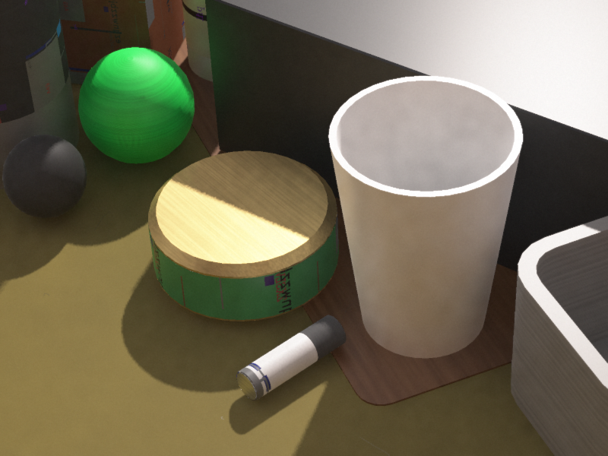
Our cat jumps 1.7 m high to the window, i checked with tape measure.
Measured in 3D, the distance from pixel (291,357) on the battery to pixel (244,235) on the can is 0.06 m.
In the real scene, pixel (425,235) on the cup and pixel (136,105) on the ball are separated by 0.19 m, point to point.
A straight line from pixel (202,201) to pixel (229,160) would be 0.03 m long.
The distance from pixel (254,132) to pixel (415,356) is 0.15 m.
